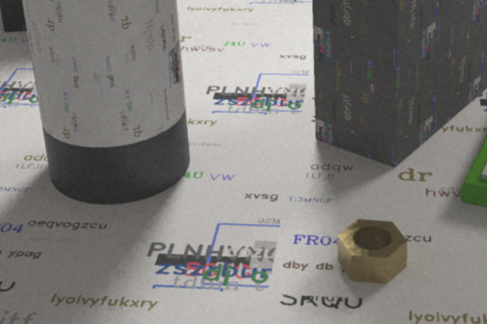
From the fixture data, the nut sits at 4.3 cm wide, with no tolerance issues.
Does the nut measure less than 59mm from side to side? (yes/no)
yes
